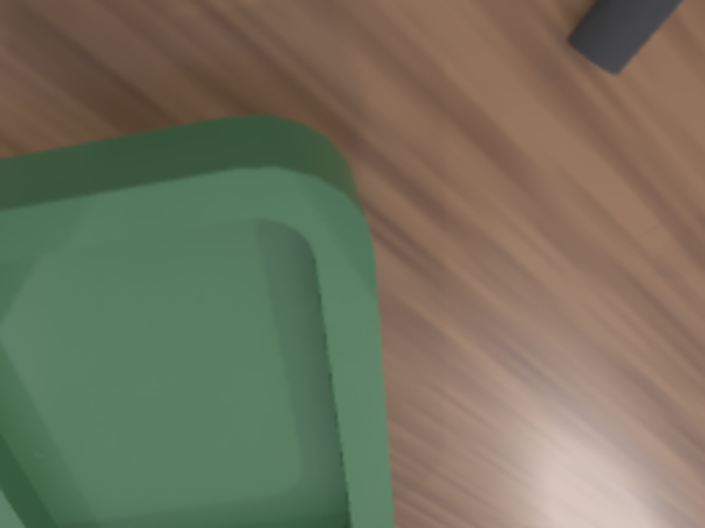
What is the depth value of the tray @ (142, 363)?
111 millimetres
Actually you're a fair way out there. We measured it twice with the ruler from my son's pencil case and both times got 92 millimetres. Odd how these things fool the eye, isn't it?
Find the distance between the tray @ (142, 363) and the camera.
92 millimetres
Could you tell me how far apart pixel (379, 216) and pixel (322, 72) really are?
19 millimetres
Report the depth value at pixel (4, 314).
83 millimetres
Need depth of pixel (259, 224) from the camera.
81 millimetres
